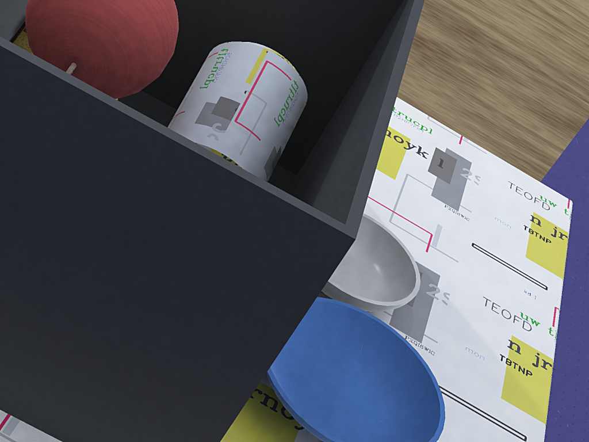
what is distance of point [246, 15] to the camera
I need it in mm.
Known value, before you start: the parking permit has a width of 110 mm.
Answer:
753
